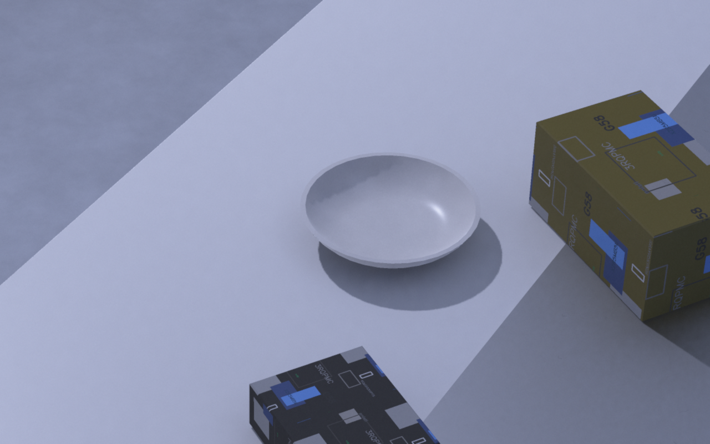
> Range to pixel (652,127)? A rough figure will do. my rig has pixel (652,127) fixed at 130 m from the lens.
It looks closer to 131cm, so I'd double-check that 130 m.
